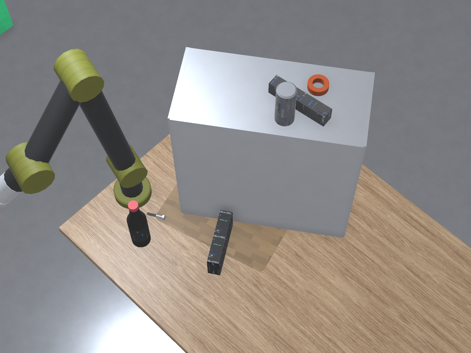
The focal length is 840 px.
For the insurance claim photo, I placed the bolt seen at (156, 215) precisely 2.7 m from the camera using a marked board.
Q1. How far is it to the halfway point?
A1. 1.35 m

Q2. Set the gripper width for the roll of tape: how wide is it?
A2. around 0.06 m

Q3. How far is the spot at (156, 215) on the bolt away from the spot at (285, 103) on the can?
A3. around 0.75 m

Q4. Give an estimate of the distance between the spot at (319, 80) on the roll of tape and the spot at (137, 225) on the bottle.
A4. around 0.71 m

